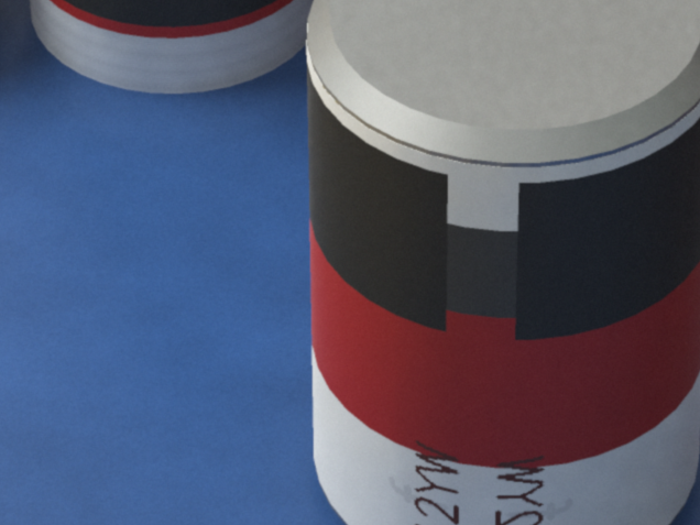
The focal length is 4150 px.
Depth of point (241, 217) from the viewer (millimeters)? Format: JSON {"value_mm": 858}
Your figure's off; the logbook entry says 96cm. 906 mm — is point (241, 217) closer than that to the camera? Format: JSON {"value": false}
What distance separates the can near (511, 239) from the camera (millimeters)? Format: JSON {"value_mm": 800}
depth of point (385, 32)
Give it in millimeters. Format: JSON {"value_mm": 811}
